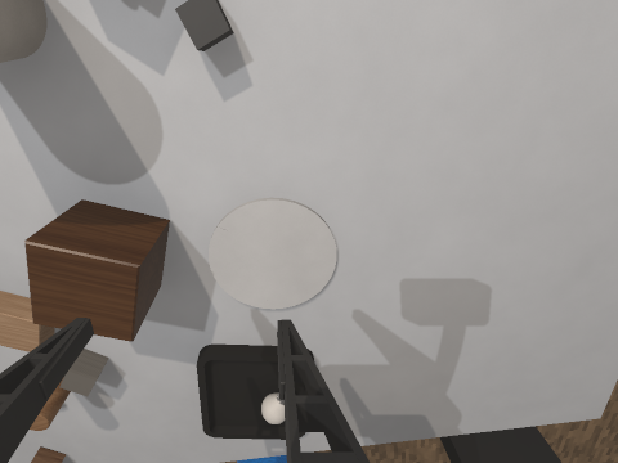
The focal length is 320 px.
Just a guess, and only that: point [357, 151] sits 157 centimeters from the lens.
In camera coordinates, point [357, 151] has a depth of 21 centimeters.
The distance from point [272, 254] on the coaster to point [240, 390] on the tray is 16 centimeters.
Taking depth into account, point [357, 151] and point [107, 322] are 19 centimeters apart.
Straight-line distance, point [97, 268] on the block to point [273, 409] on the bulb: 20 centimeters.
